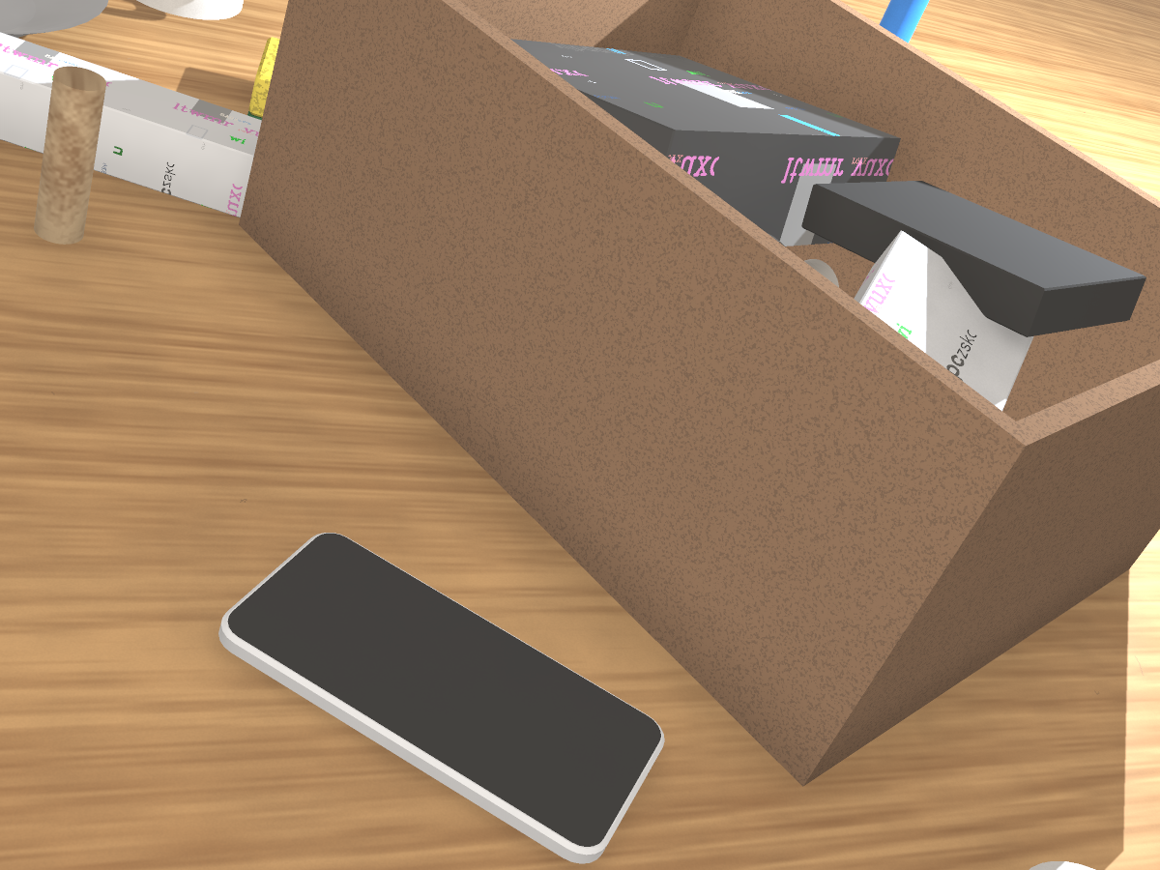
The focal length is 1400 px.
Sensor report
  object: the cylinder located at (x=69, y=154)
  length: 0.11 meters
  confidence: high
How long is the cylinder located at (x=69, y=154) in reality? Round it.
0.11 meters
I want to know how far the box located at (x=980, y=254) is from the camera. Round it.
0.82 meters
